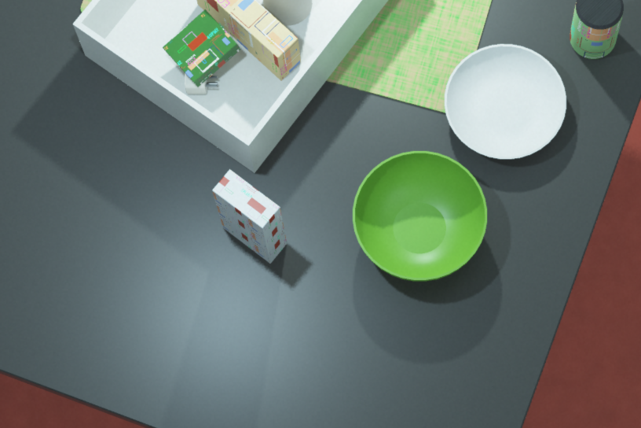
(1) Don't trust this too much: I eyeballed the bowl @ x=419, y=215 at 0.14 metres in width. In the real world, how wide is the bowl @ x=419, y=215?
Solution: 0.18 metres
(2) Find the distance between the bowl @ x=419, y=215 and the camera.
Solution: 2.98 metres
